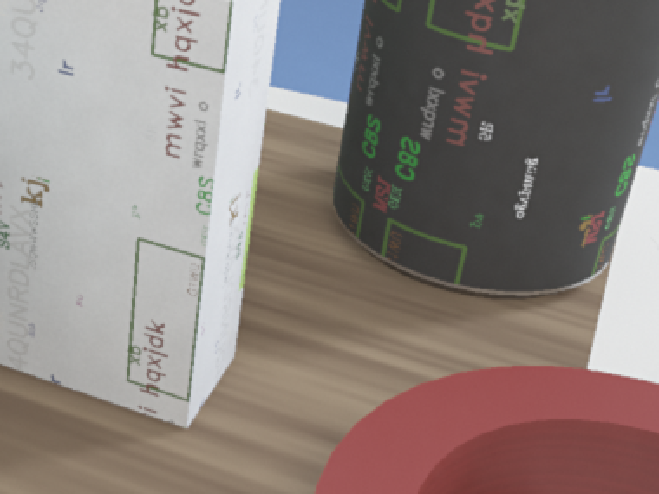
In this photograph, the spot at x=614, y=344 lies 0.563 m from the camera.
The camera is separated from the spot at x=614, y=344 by 0.563 m.
